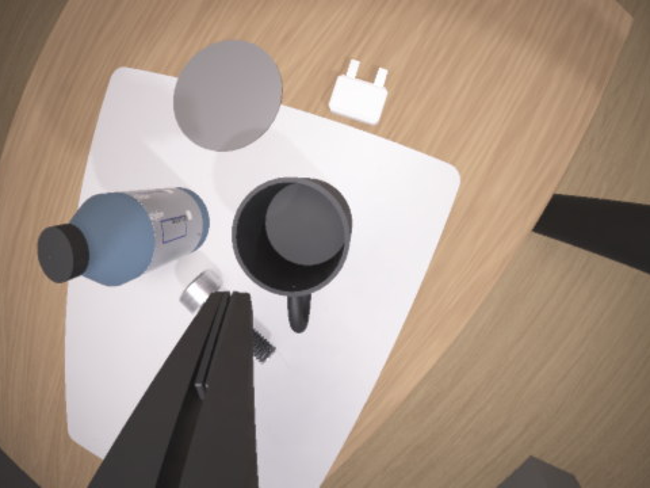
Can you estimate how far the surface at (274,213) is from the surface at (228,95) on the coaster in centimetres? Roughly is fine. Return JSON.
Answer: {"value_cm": 10}
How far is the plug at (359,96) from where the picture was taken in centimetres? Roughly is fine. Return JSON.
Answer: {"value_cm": 25}
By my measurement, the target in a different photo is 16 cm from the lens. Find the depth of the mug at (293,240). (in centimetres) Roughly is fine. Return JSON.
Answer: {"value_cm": 29}
